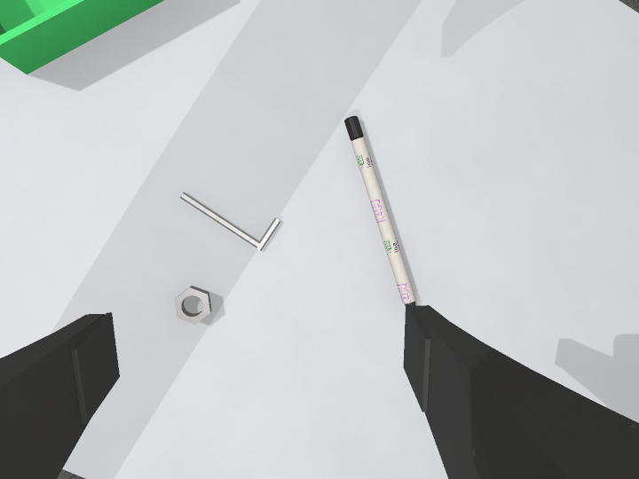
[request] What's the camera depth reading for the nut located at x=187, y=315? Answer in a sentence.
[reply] The nut located at x=187, y=315 has a depth from the camera of 28.1 centimetres.
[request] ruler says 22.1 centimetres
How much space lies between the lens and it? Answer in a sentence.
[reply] The distance between the lens and the nut located at x=187, y=315 is 22.1 centimetres.
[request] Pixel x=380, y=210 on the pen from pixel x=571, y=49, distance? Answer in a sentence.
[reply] Measured point to point, pixel x=380, y=210 on the pen and pixel x=571, y=49 are 13.5 centimetres apart.
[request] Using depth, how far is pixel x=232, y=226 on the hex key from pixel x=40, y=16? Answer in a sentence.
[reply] Taking depth into account, pixel x=232, y=226 on the hex key and pixel x=40, y=16 are 11.3 centimetres apart.
